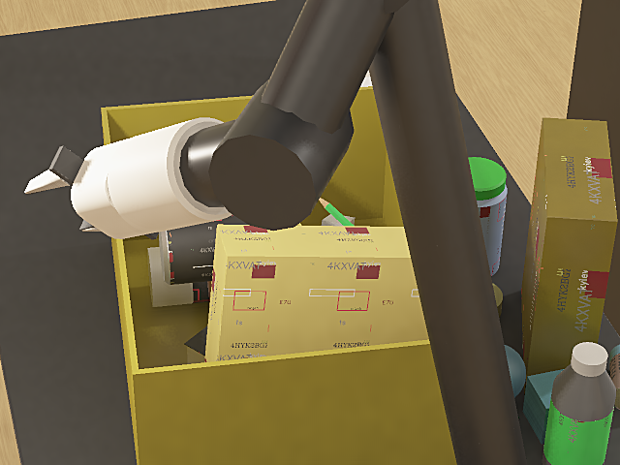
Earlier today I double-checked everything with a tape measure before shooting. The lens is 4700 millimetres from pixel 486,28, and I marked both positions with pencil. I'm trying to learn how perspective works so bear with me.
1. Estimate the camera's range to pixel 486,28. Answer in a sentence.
The z-distance from the camera to pixel 486,28 is 4700 millimetres.
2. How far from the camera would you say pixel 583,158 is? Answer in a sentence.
The camera is separated from pixel 583,158 by 1923 millimetres.
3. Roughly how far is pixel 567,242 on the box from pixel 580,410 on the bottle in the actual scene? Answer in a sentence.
The straight-line distance between pixel 567,242 on the box and pixel 580,410 on the bottle is 196 millimetres.
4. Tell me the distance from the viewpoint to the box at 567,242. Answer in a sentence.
The camera is separated from the box at 567,242 by 1849 millimetres.
